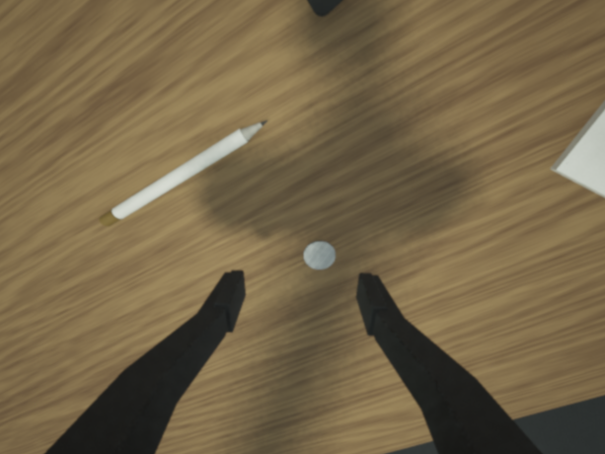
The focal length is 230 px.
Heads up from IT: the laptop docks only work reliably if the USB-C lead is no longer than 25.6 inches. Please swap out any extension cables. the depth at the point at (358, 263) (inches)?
6.5
